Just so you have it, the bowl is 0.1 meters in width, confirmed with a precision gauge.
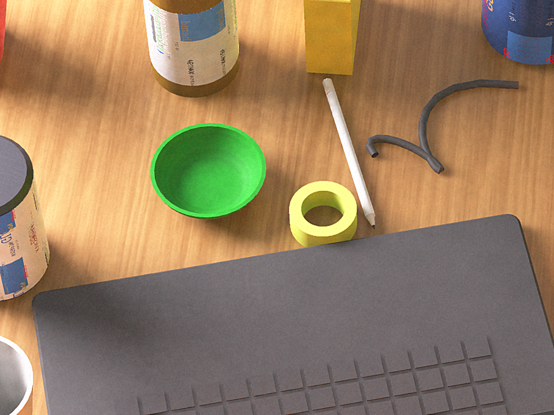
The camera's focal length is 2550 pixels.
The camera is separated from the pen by 2.25 meters.
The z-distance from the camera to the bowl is 2.24 meters.
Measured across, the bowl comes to 0.1 meters.
